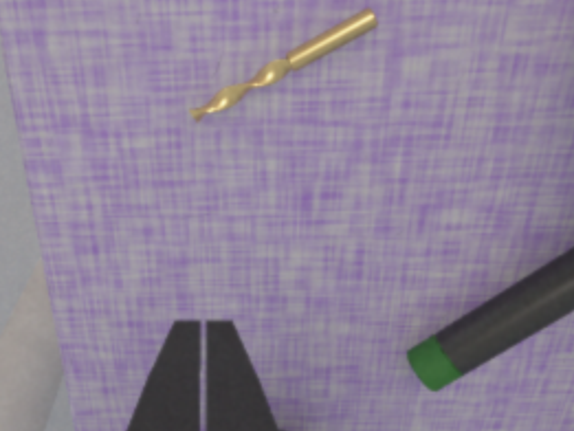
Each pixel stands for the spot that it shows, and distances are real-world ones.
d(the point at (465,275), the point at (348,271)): 1.7 inches.
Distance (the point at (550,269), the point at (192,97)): 5.3 inches.
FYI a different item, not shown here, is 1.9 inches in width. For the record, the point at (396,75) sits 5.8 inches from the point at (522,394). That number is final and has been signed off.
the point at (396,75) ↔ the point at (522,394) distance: 5.8 inches.
